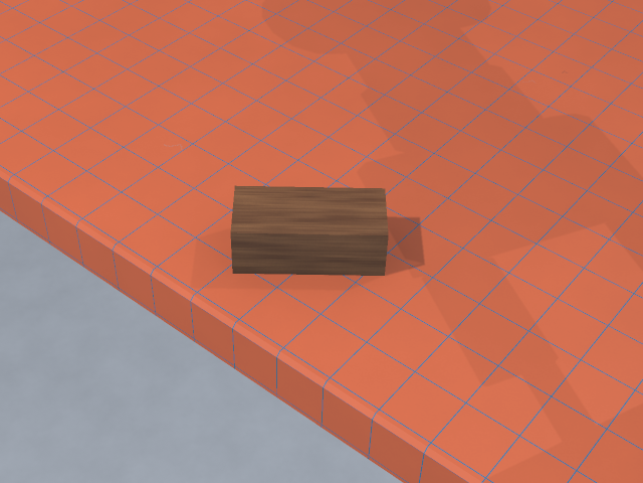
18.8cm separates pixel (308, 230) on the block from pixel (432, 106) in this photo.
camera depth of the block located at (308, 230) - 56.8cm
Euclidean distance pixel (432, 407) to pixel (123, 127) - 29.9cm
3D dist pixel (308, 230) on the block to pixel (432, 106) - 18.8cm
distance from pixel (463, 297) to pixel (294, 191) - 11.5cm
